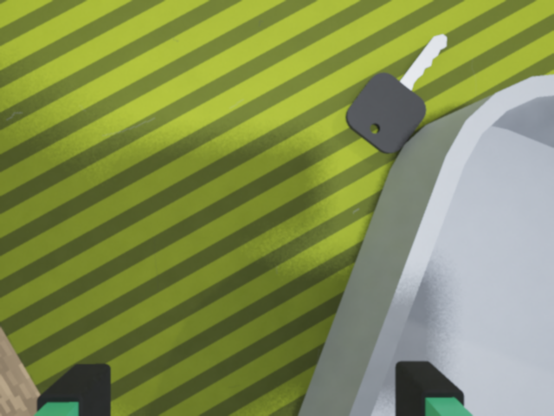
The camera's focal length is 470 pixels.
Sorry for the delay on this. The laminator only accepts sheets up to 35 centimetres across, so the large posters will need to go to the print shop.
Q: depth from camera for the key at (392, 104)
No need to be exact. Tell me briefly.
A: Around 18 centimetres.
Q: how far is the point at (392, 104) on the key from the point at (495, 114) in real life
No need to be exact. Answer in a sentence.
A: That's roughly 5 centimetres.
